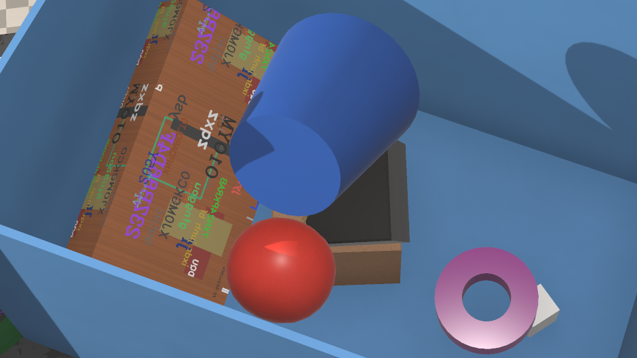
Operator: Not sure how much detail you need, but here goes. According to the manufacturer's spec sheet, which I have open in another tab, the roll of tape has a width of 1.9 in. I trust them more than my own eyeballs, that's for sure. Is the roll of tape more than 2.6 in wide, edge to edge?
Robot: No
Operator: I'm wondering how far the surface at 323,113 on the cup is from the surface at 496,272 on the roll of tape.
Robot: Straight line: 6.3 in.
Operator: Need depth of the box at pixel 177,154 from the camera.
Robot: The depth is 21.1 in.
